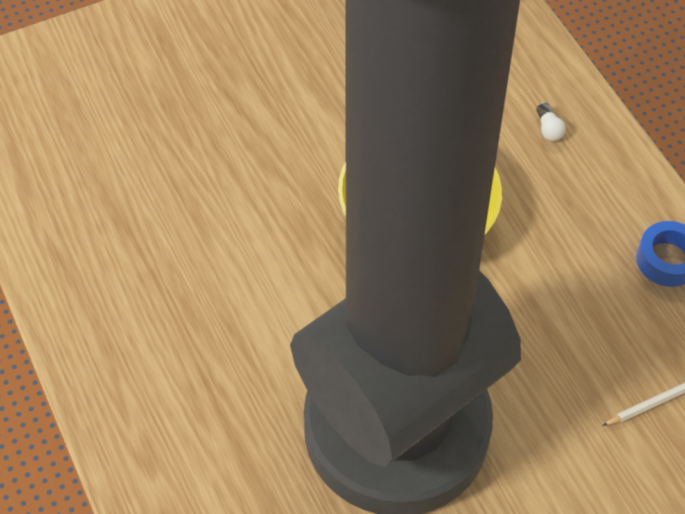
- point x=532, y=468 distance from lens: 960 millimetres.
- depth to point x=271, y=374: 998 millimetres.
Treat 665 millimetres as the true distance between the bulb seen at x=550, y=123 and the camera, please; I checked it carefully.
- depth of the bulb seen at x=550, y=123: 665 millimetres.
